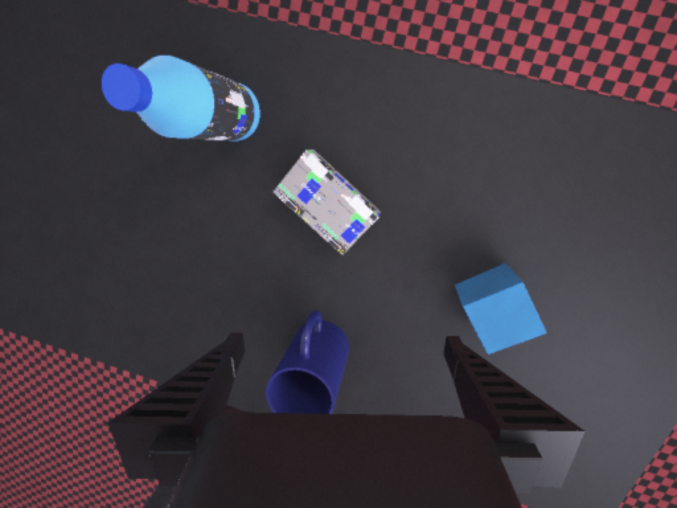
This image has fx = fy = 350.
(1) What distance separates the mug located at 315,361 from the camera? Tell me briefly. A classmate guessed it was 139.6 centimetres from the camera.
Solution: Around 38.3 centimetres.
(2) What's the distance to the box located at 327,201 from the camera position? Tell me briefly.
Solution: Somewhere near 38.7 centimetres.
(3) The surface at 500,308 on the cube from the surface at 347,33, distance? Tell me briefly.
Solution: Roughly 106.7 centimetres in a straight line.
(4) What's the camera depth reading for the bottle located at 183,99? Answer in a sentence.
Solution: I'd say 28.1 centimetres.
